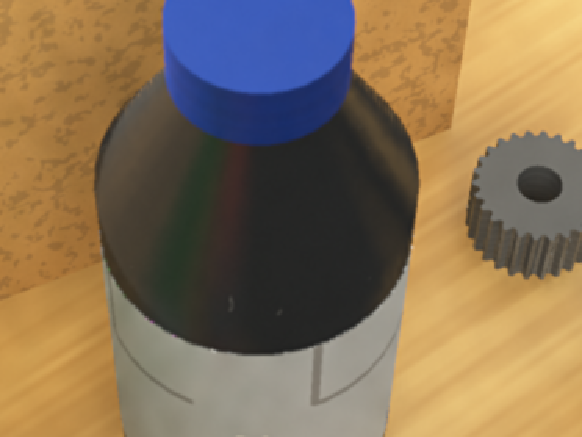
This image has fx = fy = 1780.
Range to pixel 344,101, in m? approximately 0.289m
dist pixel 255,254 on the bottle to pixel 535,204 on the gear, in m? approximately 0.131m
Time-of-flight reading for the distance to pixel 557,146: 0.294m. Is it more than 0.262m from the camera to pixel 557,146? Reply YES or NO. YES
